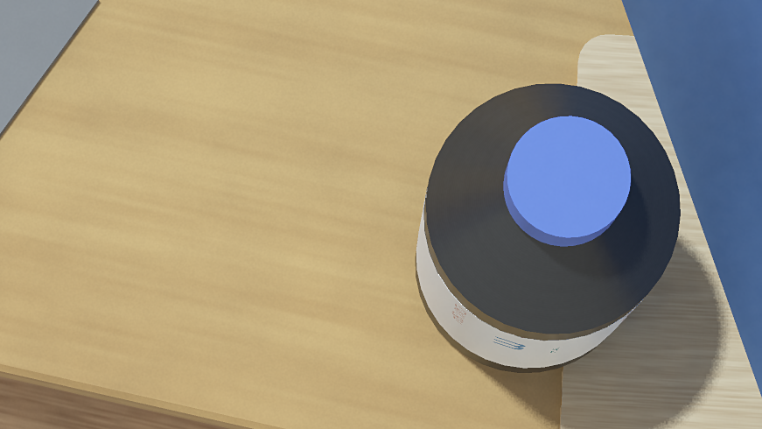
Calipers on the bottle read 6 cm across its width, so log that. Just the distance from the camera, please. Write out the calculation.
Real size = 6.0 cm (as stated)
Edge pixels: (447, 138), (630, 311)
Size in pixels = √((630 − 447)² + (311 − 138)²) = 252 px
Focal length ≈ 2200 px
Depth = focal length × real size ÷ size in pixels = 2200 × 6.0 ÷ 252 = 52.4 cm
